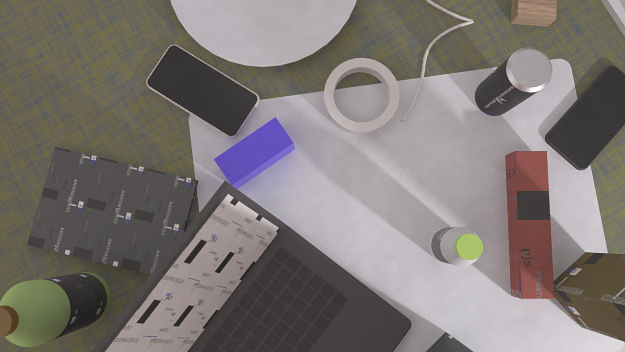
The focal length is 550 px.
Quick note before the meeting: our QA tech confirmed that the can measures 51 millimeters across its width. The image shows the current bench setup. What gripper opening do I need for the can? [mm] 51
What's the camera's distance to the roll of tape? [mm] 752
